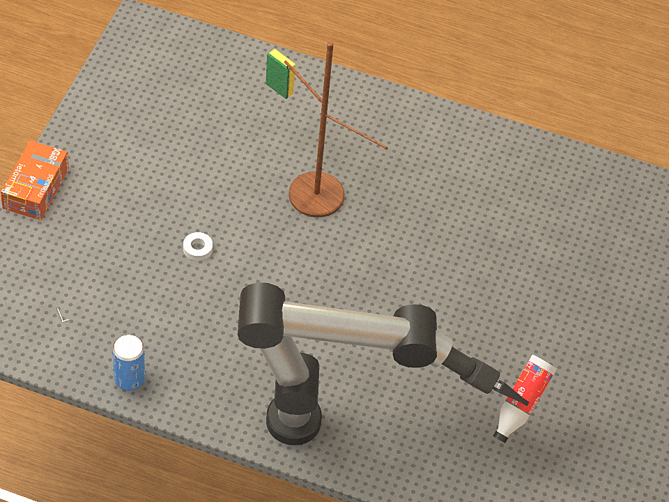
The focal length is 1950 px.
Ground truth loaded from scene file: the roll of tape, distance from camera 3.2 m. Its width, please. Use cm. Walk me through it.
Depth = 320.0 cm, as given
Endpoints: (183, 246), (212, 246)
Size in the image = 212 - 183 = 29 px
Real size = depth × size in the image / focal length = 320.0 × 29 / 1950 = 4.8 cm
